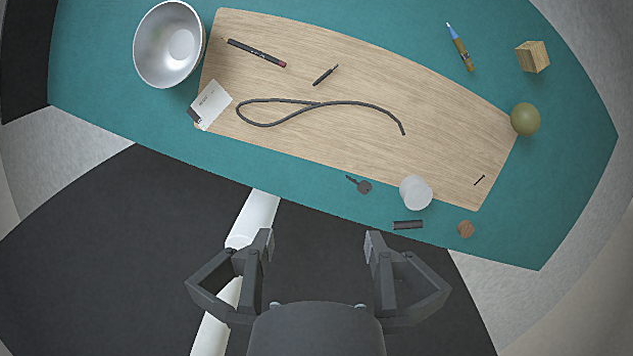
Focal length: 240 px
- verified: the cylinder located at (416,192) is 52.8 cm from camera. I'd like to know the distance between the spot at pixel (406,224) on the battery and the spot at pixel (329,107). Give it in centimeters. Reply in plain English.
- As the crow flies, the spot at pixel (406,224) on the battery to the spot at pixel (329,107) is 36.2 cm.
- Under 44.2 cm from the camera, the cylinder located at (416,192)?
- nope
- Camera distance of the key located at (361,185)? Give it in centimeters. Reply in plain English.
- Relative to the camera, the key located at (361,185) sits at a depth of 57.5 cm.
